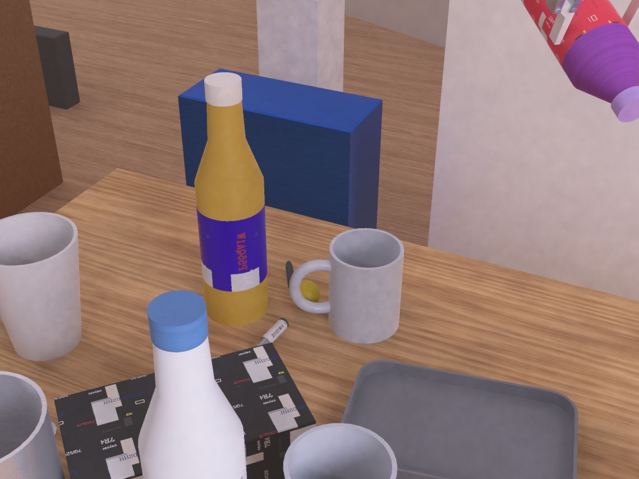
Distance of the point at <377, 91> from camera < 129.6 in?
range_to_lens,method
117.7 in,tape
Yes
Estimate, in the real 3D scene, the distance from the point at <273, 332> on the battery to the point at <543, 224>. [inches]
Approximately 47.9 in
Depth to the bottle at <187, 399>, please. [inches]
Approximately 14.7 in
